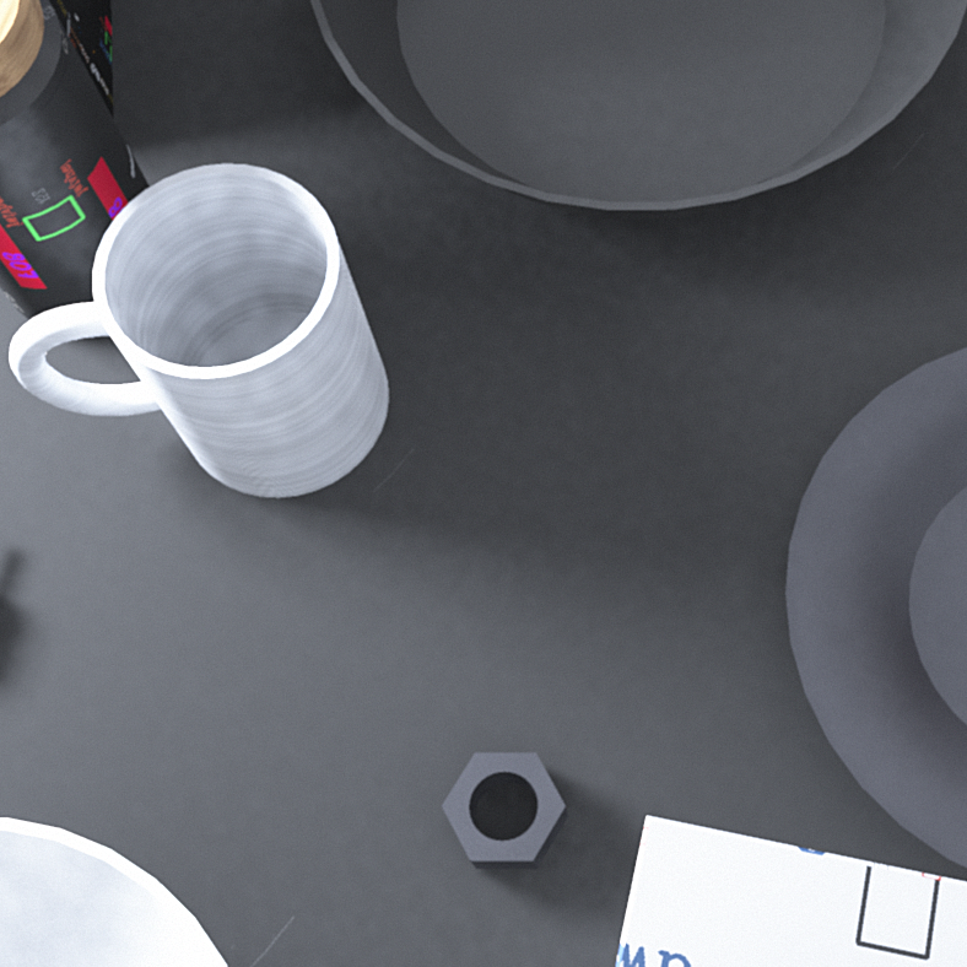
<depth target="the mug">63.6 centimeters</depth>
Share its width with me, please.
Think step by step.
Distance from the camera ≈ 63.6 cm (your figure)
Edge pixels: (97, 257), (389, 392)
Apparent size = √((389 − 97)² + (392 − 257)²) = 322 px
Focal length ≈ 1570 px
Physical size = distance from the camera × apparent size / focal length = 63.6 × 322 / 1570 = 13.0 cm
